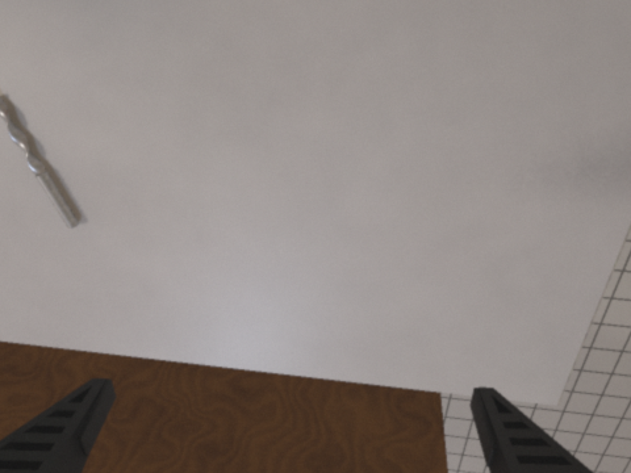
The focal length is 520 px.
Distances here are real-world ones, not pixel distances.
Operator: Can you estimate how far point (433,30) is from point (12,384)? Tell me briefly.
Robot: Roughly 0.722 meters.
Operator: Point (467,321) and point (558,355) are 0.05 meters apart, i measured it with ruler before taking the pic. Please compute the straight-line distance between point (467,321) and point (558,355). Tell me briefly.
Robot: It comes to 0.05 meters.
